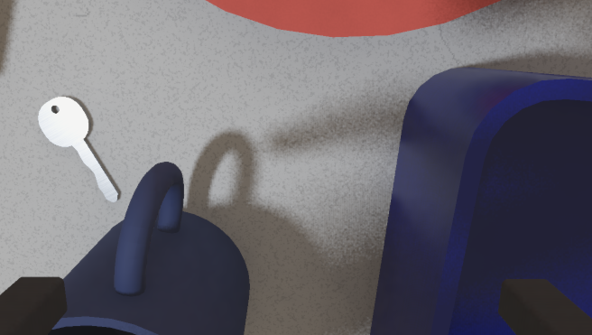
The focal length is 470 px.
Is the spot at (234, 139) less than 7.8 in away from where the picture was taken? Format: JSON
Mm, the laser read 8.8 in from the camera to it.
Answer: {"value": false}
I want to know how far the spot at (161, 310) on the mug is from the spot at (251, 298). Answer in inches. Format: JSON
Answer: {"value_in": 3.9}
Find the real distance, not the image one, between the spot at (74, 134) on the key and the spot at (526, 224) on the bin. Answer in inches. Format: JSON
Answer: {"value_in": 8.6}
